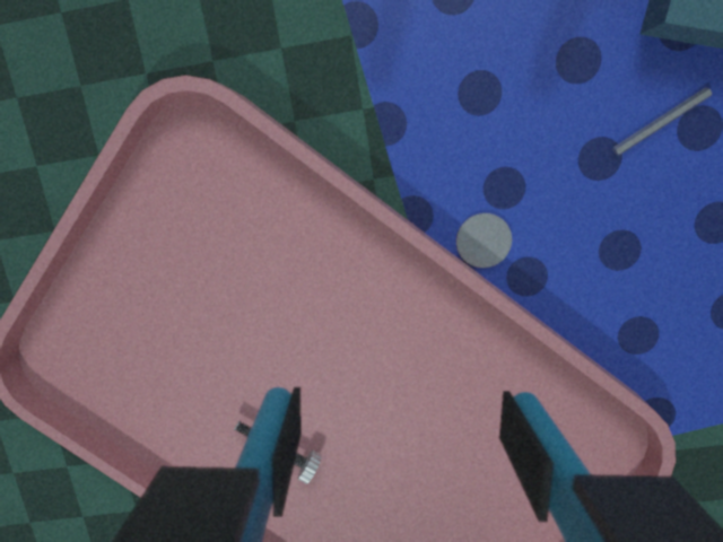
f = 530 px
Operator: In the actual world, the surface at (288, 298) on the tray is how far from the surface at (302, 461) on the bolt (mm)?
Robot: 76mm
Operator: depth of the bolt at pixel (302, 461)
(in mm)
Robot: 242mm
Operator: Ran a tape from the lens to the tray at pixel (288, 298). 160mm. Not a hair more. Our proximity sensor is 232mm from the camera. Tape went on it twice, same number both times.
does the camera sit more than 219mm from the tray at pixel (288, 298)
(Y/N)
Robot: N
